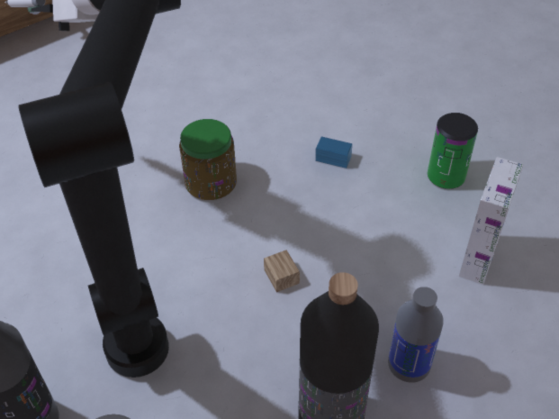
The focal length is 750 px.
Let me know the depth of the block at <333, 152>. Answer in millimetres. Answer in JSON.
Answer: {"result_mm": 1305}
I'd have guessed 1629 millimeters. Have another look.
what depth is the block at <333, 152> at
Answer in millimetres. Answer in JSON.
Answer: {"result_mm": 1305}
